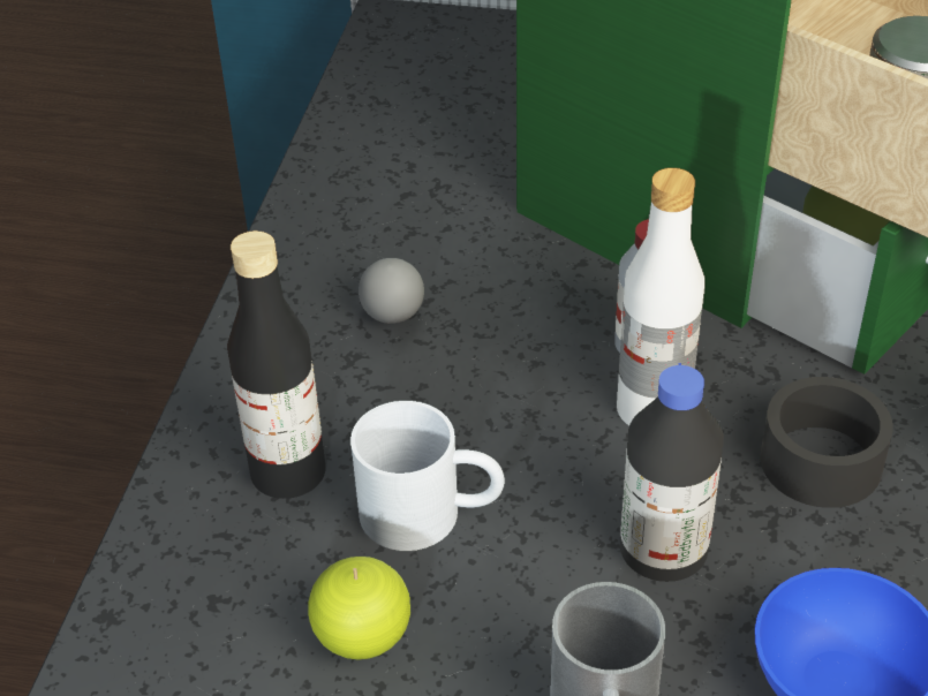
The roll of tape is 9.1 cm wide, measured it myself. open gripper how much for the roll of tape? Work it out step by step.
Physical span = 9.1 cm (as stated)
So the width is 9.1 cm.
